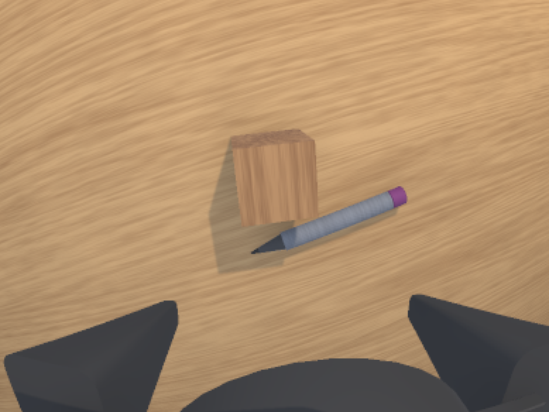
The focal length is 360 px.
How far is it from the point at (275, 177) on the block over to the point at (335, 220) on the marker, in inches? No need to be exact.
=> The distance is about 3 inches.
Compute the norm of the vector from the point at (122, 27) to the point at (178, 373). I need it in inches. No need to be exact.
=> 13 inches or so.
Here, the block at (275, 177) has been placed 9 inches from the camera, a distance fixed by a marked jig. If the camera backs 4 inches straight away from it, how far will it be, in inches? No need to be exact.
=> That would be 13 inches.
